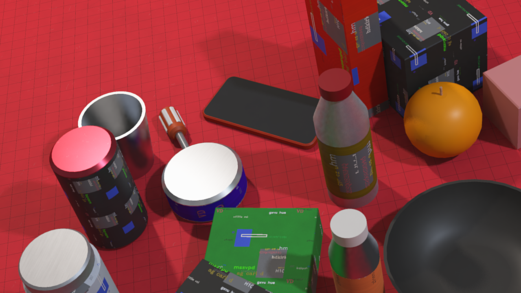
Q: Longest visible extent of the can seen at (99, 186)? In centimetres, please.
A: It's about 13.2cm long.
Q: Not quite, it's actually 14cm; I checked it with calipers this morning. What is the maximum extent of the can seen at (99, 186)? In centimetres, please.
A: 14cm end to end.
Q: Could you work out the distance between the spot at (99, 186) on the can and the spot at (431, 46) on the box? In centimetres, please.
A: 37.4cm
